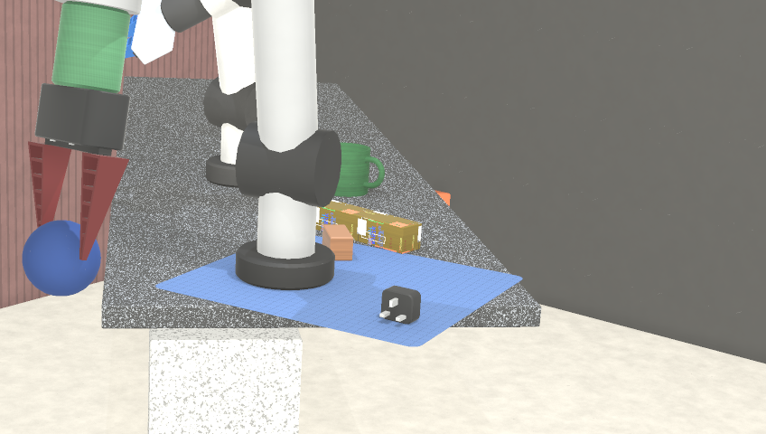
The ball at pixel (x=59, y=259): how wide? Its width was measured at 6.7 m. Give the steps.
6.7 m can't be right, so I'll go by the picture.
Depth ≈ 114.2 cm
Opposite edges: (34, 231), (87, 285)
Size in the image = √((87 - 34)² + (285 - 231)²) = 76 px
Focal length ≈ 1290 px
True size = depth · size in the image / focal length = 114.2 · 76 / 1290 = 6.7 cm
